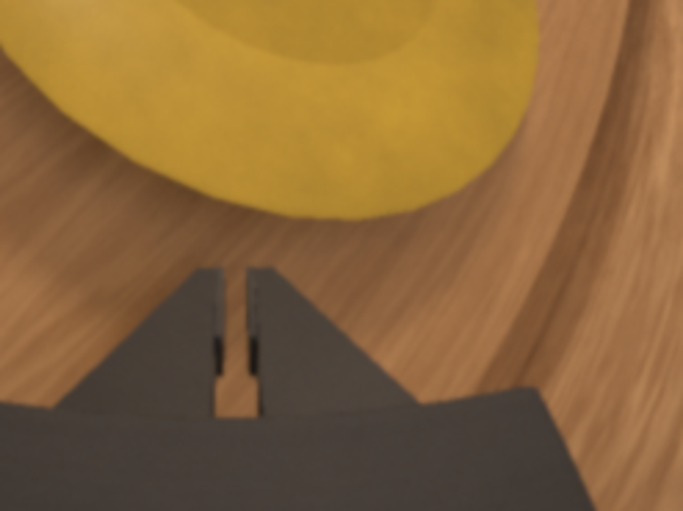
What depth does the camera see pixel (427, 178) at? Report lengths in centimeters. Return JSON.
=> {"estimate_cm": 16.7}
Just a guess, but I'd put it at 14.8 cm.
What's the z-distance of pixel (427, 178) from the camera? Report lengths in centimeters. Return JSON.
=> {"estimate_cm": 16.7}
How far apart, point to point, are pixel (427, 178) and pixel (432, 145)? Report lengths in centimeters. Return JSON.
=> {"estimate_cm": 1.5}
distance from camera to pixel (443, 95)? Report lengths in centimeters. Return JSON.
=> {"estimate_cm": 18.3}
